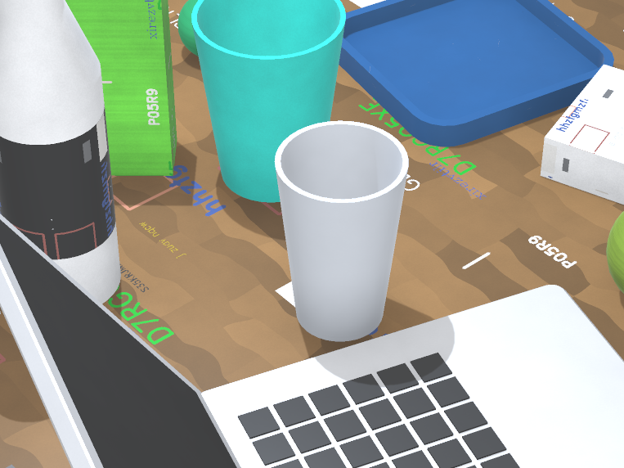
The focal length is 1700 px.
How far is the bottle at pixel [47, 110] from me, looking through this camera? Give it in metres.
0.827 metres.

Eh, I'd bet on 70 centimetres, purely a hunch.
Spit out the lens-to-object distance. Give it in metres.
0.827 metres.

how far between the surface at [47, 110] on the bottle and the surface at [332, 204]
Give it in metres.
0.146 metres.

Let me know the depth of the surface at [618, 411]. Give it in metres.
0.843 metres.

